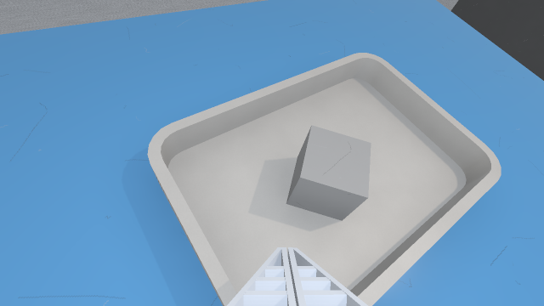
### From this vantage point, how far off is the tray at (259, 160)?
18.9 centimetres.

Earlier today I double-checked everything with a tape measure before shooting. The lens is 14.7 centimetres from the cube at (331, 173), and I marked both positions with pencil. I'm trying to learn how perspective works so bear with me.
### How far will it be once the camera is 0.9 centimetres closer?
13.8 centimetres.

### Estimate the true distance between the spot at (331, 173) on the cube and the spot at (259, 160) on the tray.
6 centimetres.

